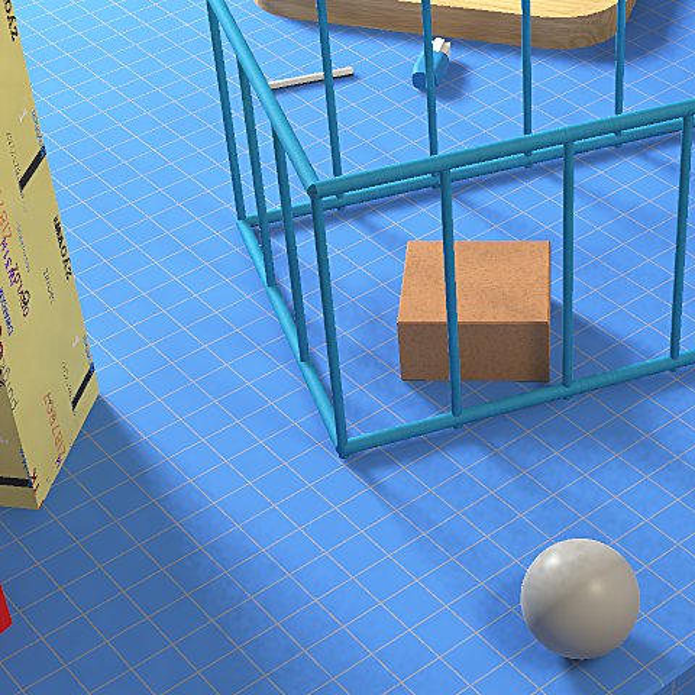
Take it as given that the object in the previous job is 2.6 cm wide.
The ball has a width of 4.1 cm.
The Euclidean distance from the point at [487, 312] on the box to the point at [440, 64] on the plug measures 25.1 cm.
